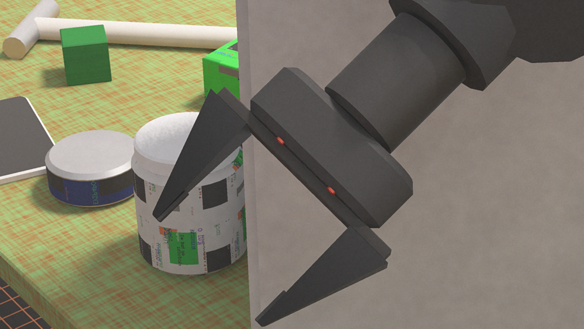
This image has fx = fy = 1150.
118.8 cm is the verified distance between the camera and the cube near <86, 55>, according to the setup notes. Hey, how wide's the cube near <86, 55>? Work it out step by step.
Distance from the camera ≈ 118.8 cm, as given
Edges: (63, 57), (108, 52)
Apparent size = sqrt((108 - 63)^2 + (57 - 52)^2) = 45 px
Actual size = distance from the camera * apparent size / focal length = 118.8 * 45 / 1150 = 4.6 cm
